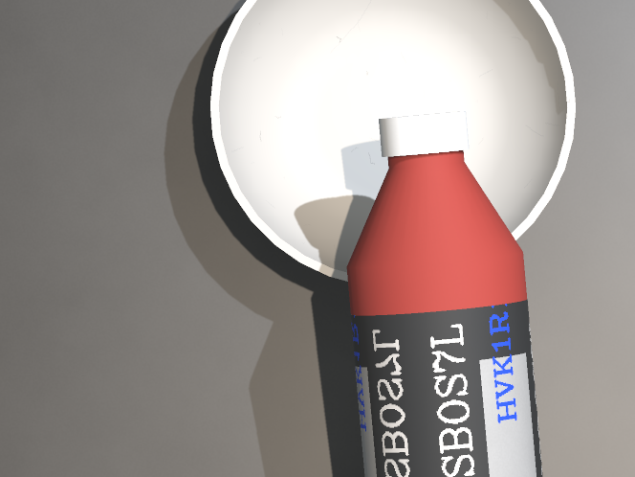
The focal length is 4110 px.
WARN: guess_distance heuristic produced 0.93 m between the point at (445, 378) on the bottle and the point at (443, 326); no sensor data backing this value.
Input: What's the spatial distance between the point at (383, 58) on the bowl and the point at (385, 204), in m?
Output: 0.1 m
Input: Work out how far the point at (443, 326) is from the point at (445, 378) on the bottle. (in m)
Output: 0.02 m
